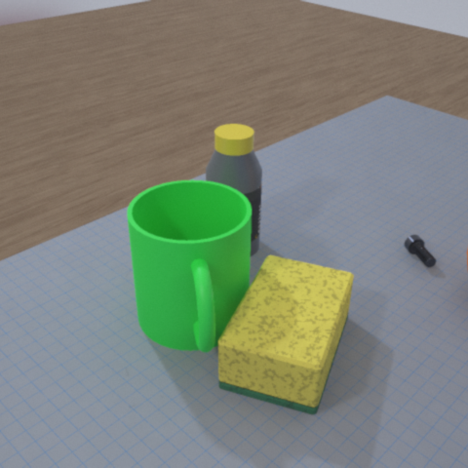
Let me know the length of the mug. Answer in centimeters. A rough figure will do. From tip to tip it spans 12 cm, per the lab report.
12 cm.
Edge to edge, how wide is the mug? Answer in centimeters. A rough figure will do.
8 cm.
